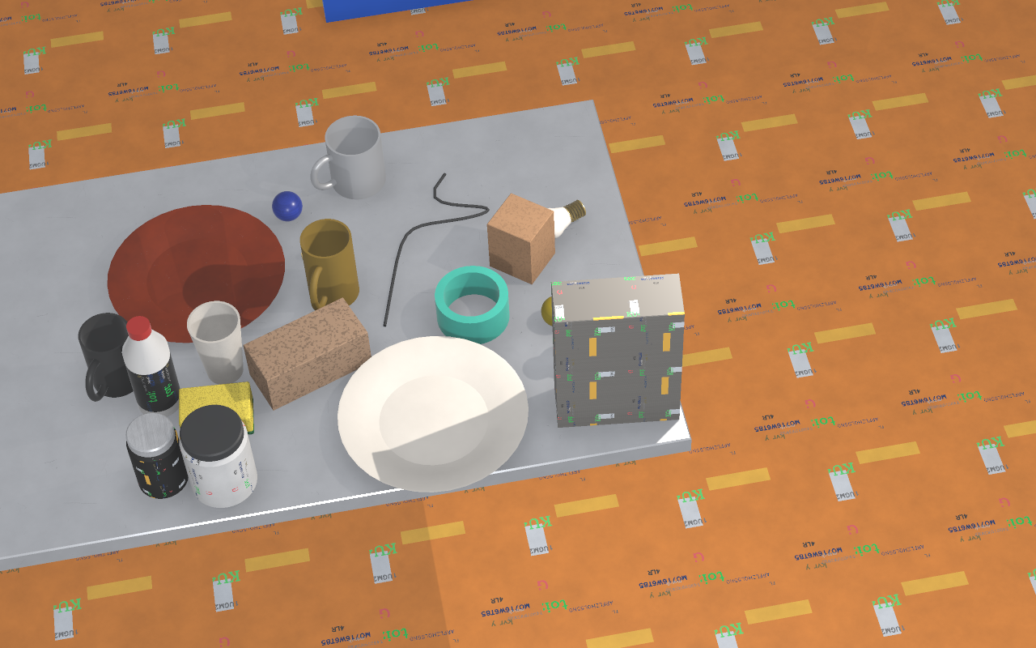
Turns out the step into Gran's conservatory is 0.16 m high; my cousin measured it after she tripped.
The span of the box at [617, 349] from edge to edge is 0.16 m.
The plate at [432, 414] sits 2.72 m from the camera.
